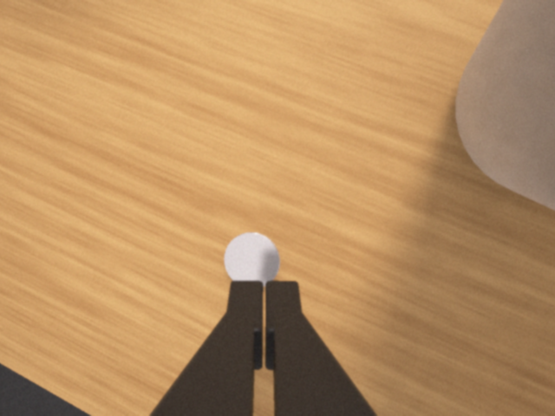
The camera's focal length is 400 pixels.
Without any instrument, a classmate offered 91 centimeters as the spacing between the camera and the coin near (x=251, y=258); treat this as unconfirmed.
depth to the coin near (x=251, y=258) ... 15.4 centimeters
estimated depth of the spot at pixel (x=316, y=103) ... 14.6 centimeters
